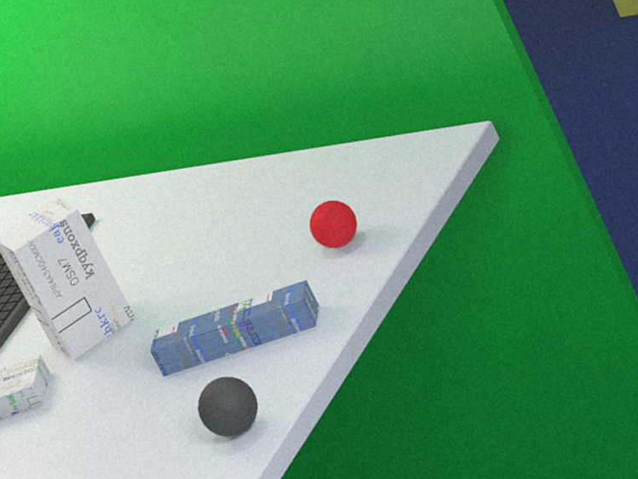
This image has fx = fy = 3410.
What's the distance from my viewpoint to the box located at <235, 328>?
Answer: 3.93 m
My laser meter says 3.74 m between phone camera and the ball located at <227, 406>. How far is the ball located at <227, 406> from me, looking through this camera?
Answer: 3.74 m
